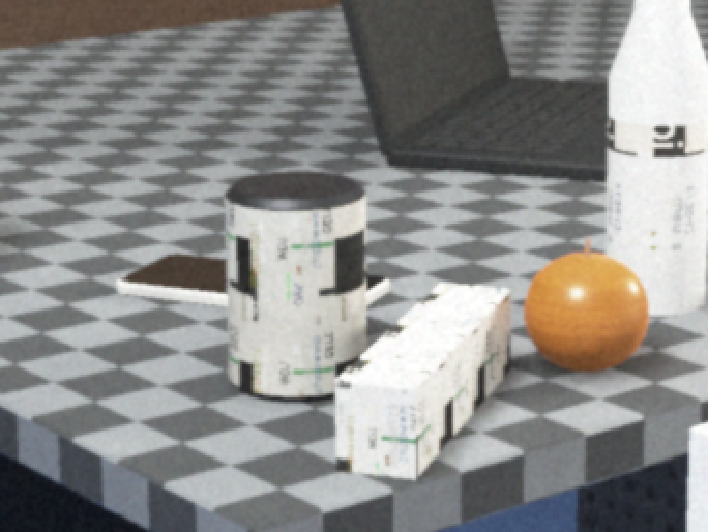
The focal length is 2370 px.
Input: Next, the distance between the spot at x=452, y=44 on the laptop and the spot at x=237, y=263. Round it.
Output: 73 cm
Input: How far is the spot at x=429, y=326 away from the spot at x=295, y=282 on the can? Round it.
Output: 7 cm
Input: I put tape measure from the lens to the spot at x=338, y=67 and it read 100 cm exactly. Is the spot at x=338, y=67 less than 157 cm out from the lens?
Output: Yes
